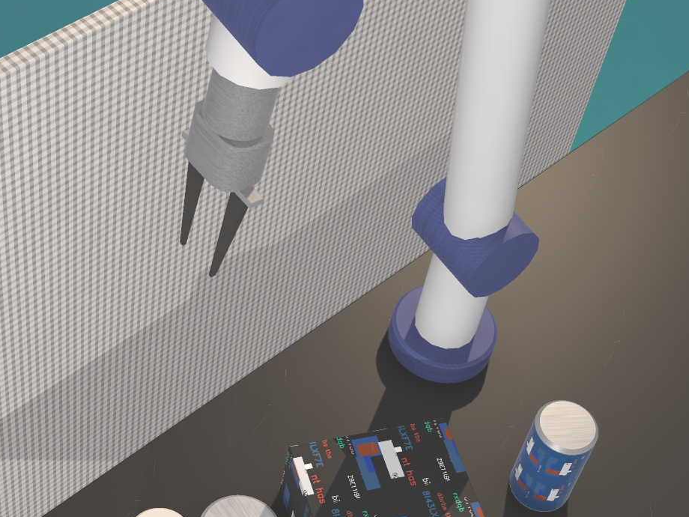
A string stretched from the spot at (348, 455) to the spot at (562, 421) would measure 0.22 meters.
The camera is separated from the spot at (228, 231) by 1.21 meters.
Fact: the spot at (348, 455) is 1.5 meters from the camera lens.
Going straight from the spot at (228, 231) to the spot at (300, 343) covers 0.48 meters.
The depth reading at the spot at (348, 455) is 1.5 meters.
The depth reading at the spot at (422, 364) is 1.66 meters.
